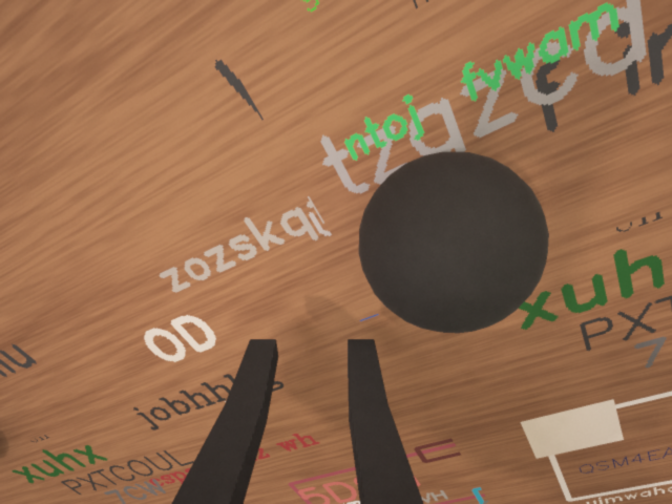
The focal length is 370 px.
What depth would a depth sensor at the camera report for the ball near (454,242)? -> 3.6 inches
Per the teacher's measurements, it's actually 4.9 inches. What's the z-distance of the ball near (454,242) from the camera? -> 4.9 inches
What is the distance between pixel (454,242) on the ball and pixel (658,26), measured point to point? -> 5.2 inches
